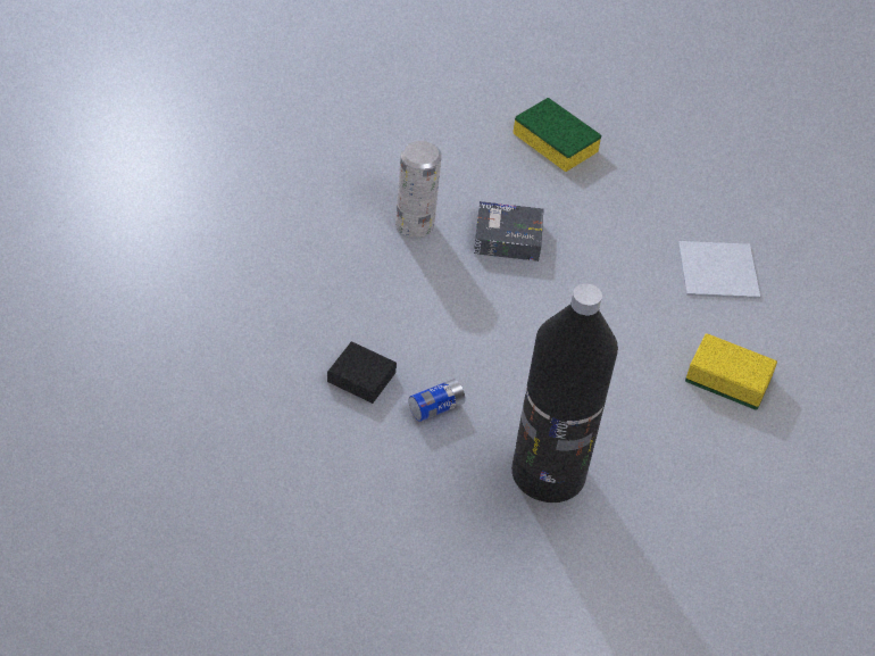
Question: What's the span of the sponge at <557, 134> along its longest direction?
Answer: Around 11 cm

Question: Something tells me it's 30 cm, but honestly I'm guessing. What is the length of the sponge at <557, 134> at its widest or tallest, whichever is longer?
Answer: Around 11 cm

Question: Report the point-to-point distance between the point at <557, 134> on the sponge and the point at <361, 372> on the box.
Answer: Around 52 cm

